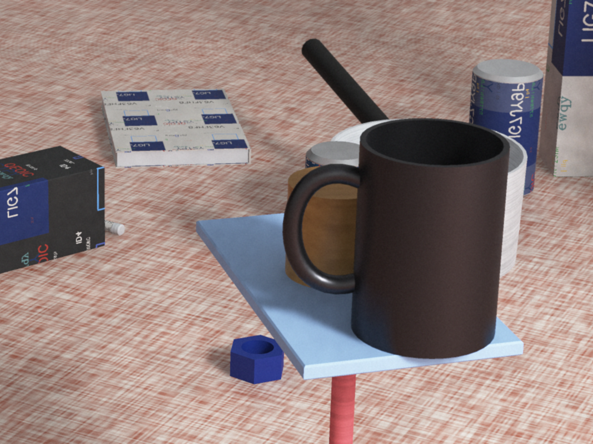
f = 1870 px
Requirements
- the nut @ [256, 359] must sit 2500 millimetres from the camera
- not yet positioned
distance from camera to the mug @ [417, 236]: 901 millimetres.
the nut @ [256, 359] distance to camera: 1384 millimetres.
